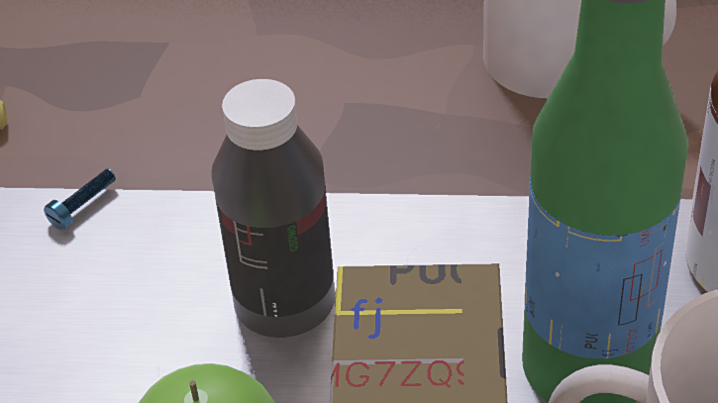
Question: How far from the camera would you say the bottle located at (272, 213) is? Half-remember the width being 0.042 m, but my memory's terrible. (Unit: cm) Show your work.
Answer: Physical size ≈ 4.7 cm
Endpoints: (217, 216), (326, 199)
Size in the image = √((326 − 217)² + (216 − 199)²) = 110 px
Focal length ≈ 1370 px
Depth = focal length × physical size / size in the image = 1370 × 4.7 / 110 = 58.5 cm
